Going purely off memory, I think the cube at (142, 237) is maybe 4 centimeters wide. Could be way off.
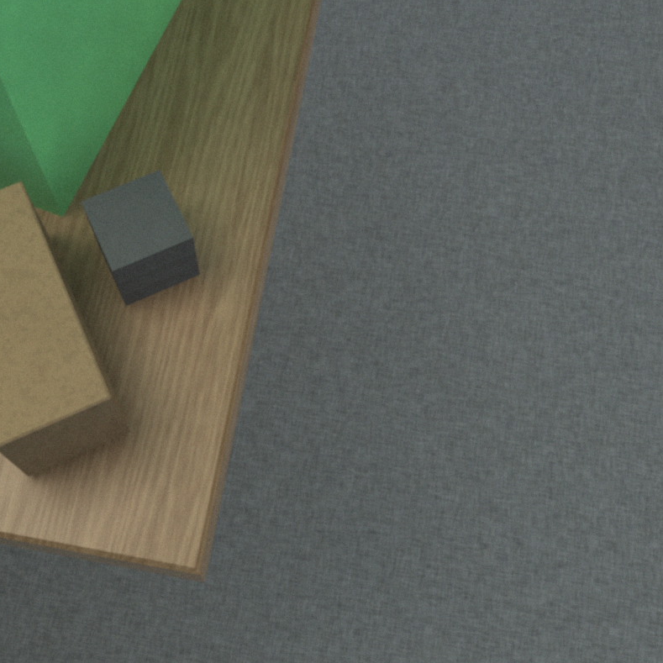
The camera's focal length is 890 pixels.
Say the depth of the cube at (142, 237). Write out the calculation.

True size: about 3.3 cm
Edge pixels: (103, 253), (183, 219)
Size in the image = sqrt((183 - 103)^2 + (253 - 219)^2) = 87 px
Depth = focal length * true size / size in the image = 890 * 3.3 / 87 = 33.8 cm
